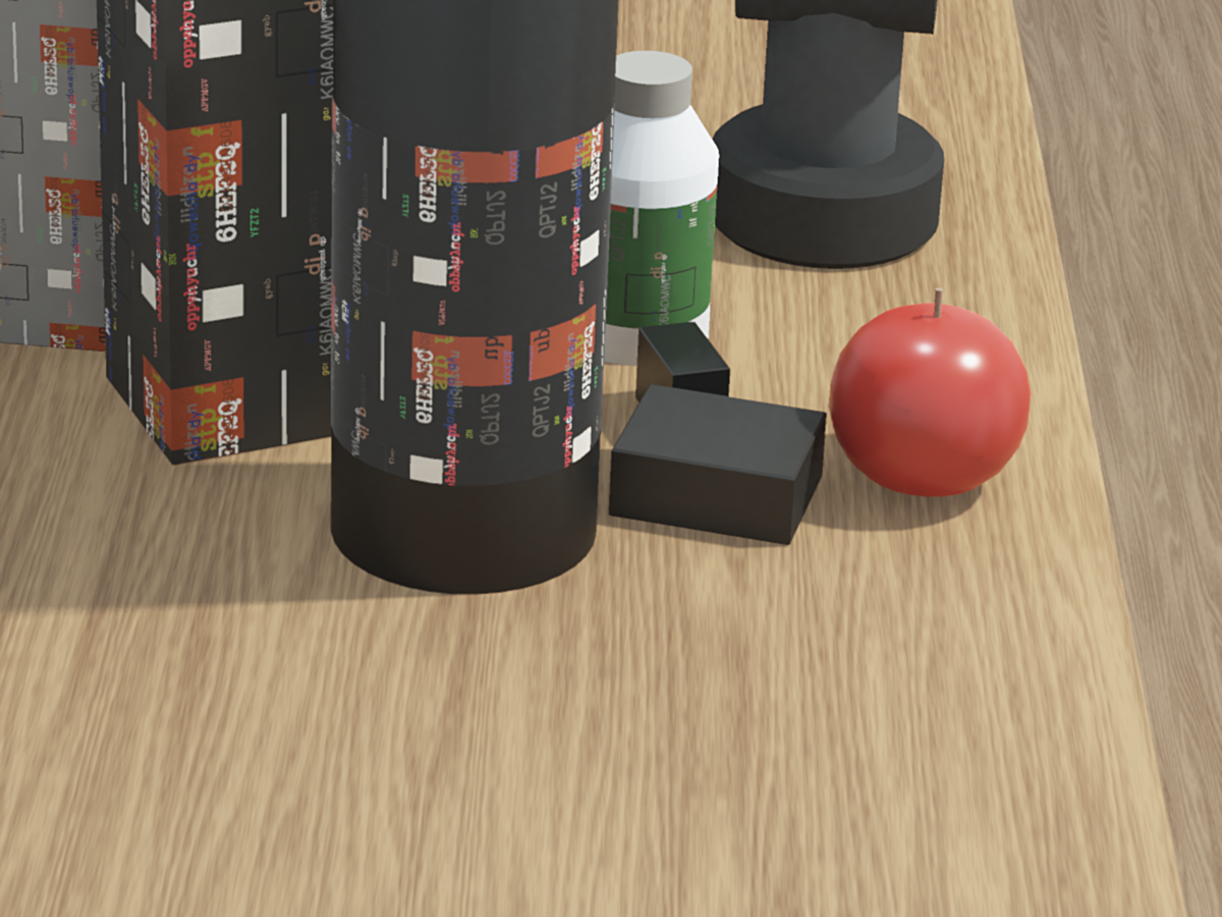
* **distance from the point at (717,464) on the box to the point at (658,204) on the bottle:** 0.13 meters.
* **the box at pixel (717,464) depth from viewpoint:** 1.29 meters.
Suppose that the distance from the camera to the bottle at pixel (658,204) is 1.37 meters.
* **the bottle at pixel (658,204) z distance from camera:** 1.37 meters.
